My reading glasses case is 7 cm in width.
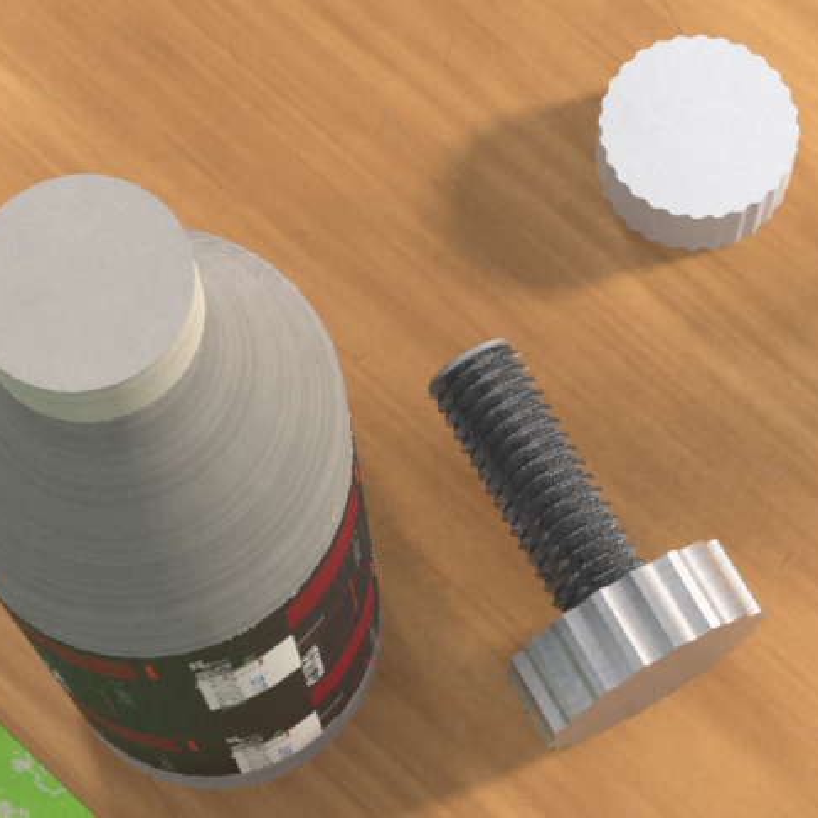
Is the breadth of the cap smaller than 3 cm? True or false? False
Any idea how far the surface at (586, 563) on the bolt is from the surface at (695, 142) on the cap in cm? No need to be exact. 10
